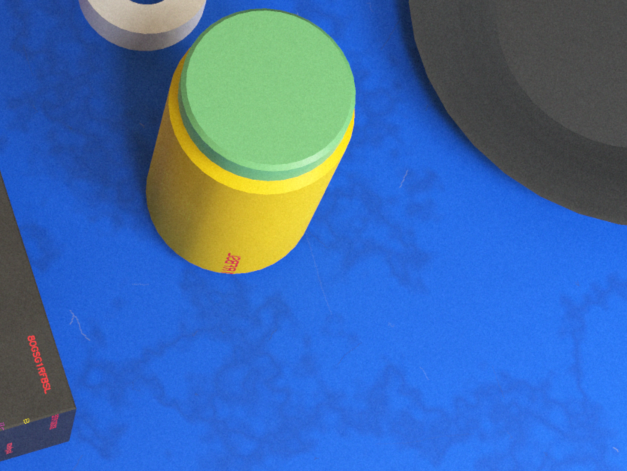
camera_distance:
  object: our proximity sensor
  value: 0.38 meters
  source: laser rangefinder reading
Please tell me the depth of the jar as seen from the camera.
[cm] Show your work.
Real span ≈ 7.6 cm
Endpoints: (161, 119), (338, 163)
Span in the image = √((338 - 161)² + (163 - 119)²) = 182 px
Focal length ≈ 1960 px
Distance from the camera = focal length · real span / span in the image = 1960 · 7.6 / 182 = 81.8 cm
